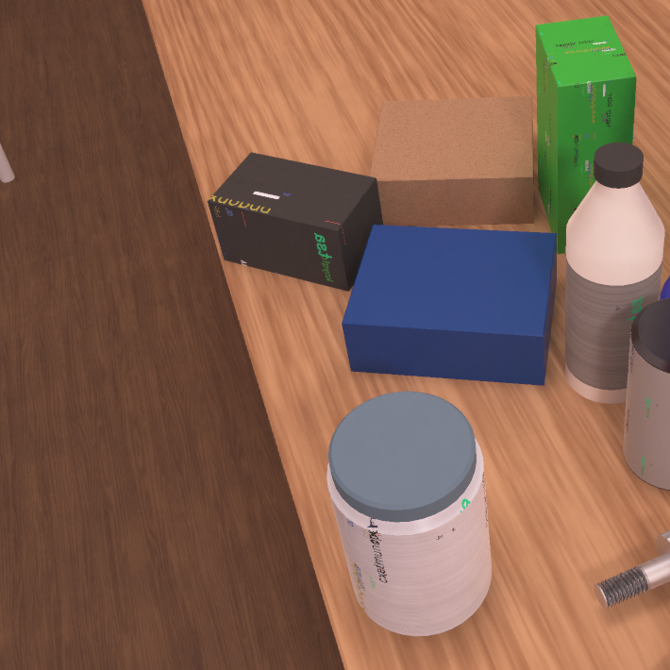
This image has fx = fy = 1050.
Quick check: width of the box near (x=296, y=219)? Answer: 133 mm
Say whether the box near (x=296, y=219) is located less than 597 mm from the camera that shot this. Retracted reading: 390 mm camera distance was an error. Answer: No
